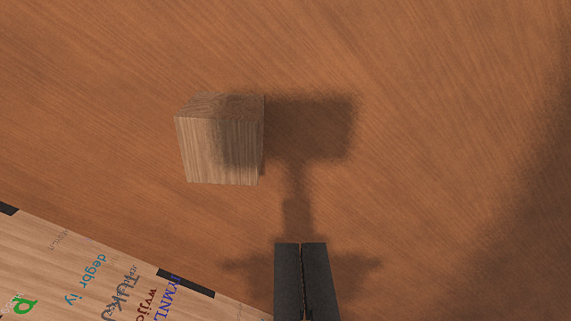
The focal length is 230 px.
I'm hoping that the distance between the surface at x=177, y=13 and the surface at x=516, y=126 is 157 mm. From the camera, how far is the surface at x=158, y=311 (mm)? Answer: Estimated at 251 mm.
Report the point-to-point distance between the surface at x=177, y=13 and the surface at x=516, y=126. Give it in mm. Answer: About 246 mm apart.
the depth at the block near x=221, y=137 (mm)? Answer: About 130 mm from the camera.
